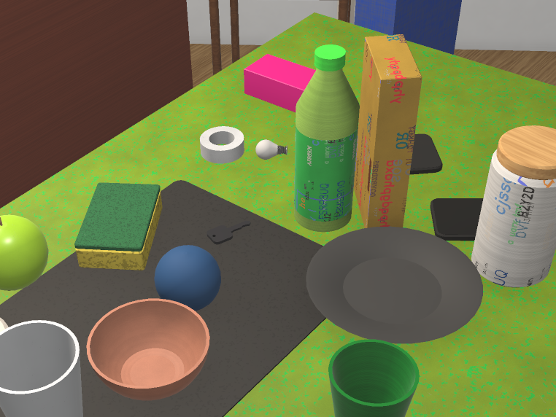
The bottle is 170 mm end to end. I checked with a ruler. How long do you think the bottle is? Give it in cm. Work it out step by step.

Actual size = 17.0 cm (given)
There's nothing to calculate: the length is 17.0 cm.
